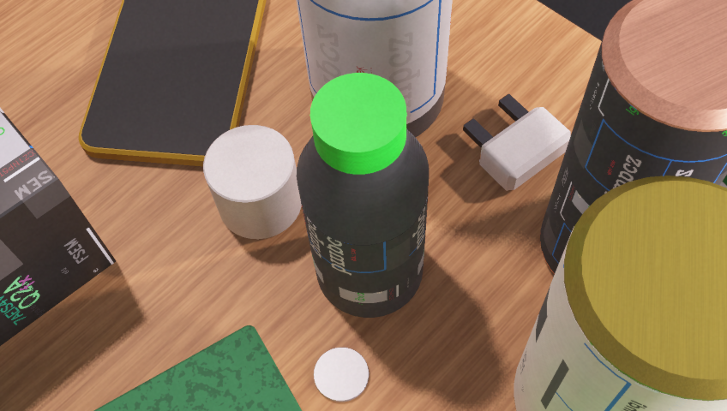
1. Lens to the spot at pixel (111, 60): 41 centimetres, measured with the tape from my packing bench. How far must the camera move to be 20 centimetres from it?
That would be 21 centimetres.
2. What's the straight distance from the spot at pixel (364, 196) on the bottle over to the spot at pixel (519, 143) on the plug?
The distance from the spot at pixel (364, 196) on the bottle to the spot at pixel (519, 143) on the plug is 12.4 centimetres.
